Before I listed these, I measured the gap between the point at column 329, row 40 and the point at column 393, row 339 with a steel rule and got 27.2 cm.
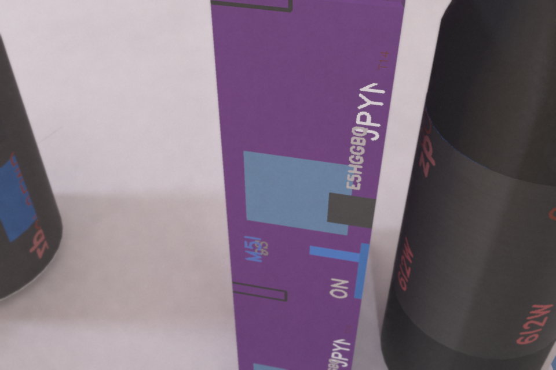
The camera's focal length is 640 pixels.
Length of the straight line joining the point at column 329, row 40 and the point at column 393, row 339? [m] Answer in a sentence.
The 3D distance between the point at column 329, row 40 and the point at column 393, row 339 comes to 0.272 metres.
